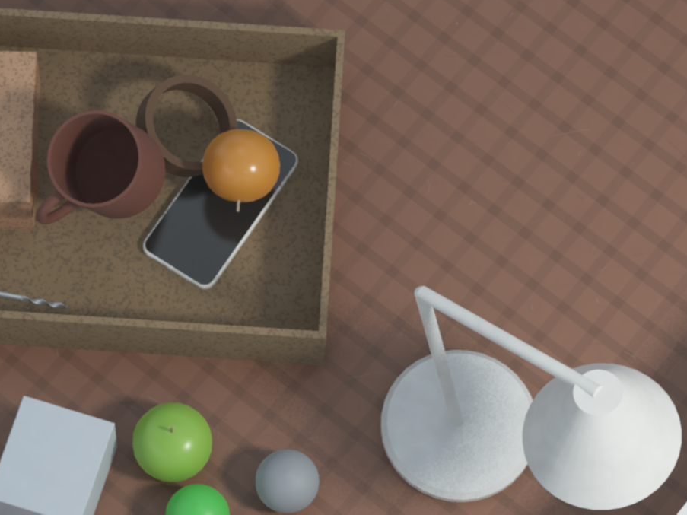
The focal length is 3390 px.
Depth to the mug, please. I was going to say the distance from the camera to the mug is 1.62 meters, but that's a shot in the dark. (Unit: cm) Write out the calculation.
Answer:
True span ~ 10.7 cm
Opposite edges: (48, 168), (163, 160)
Apparent span = sqrt((163 - 48)**2 + (168 - 160)**2) = 115 px
Distance from the camera = focal length * true span / apparent span = 3390 * 10.7 / 115 = 315.4 cm
